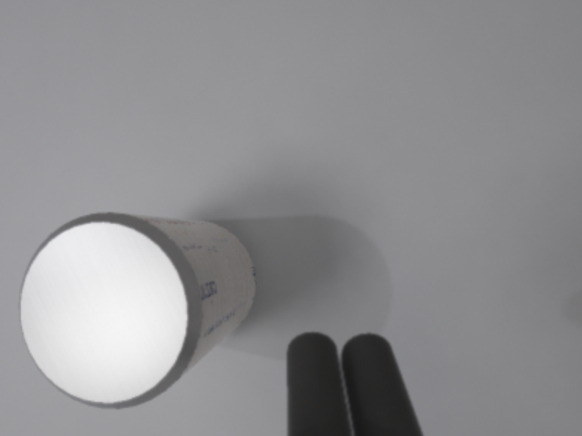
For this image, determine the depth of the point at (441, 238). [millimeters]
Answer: 249 mm
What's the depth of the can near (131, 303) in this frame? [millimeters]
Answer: 154 mm
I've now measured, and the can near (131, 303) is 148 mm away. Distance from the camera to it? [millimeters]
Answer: 148 mm
